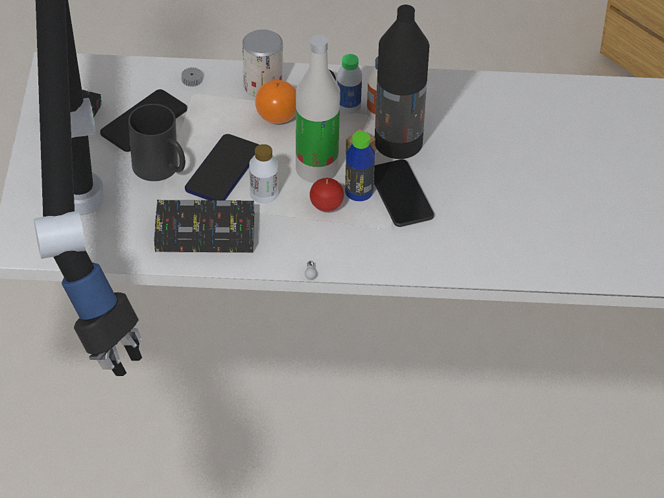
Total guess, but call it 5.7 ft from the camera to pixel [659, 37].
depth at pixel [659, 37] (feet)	15.8
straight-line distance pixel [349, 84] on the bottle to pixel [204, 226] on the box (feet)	1.3
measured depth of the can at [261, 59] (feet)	11.6
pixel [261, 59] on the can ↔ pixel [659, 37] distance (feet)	5.2
